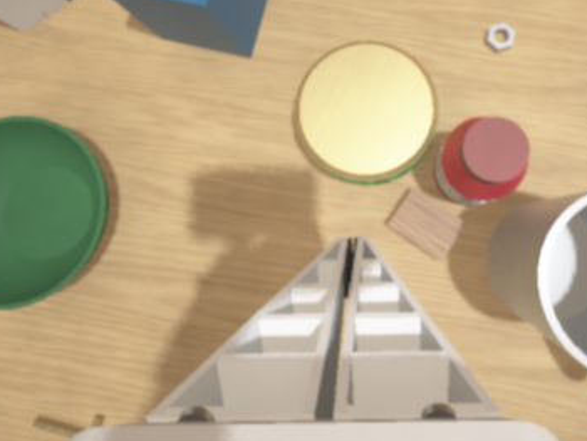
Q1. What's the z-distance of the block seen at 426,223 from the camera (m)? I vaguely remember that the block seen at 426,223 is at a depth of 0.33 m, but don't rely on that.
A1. 0.278 m

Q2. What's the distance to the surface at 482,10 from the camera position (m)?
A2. 0.285 m

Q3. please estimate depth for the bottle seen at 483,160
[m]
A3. 0.2 m

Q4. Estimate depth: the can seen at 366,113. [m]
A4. 0.267 m

